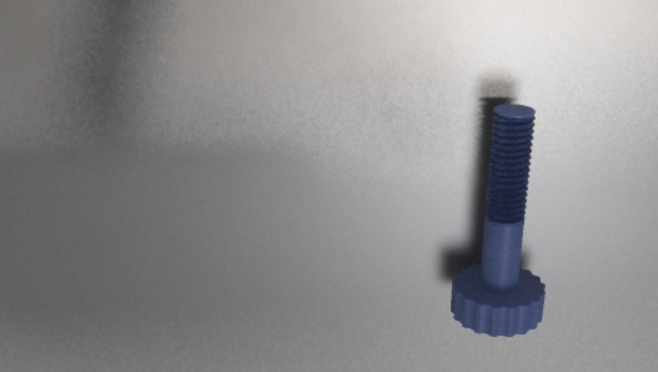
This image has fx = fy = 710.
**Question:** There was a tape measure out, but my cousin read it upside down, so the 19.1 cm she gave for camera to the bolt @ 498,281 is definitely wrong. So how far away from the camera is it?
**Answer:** about 17.4 cm

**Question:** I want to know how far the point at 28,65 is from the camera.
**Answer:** about 17.8 cm

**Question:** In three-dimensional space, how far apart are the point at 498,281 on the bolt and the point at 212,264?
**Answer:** about 7.6 cm

